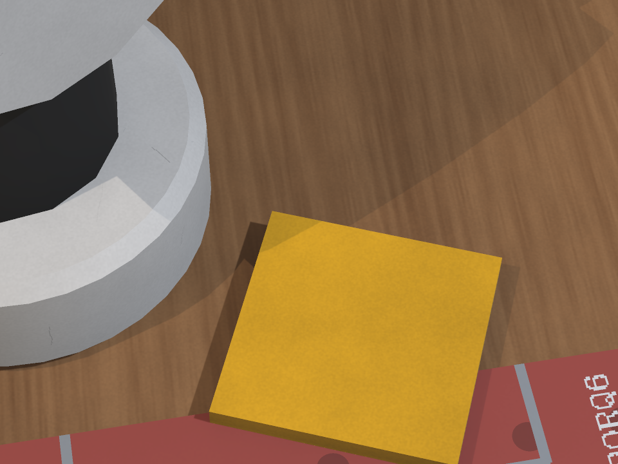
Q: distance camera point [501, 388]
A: around 42cm
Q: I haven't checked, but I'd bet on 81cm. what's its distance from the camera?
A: around 42cm
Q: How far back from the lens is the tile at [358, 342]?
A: around 42cm
